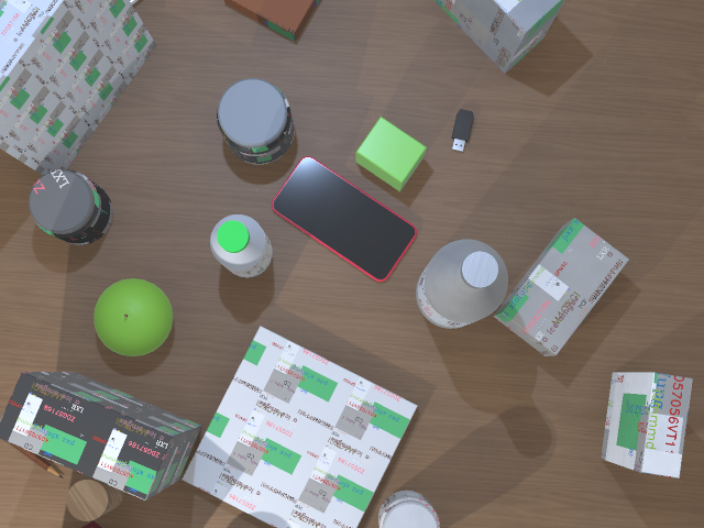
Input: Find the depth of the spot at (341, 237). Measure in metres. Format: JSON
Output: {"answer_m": 1.289}
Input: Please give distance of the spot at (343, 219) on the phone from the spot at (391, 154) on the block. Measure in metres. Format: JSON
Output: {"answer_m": 0.095}
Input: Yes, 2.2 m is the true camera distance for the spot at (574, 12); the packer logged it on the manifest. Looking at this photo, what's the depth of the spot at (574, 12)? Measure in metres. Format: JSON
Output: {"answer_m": 2.2}
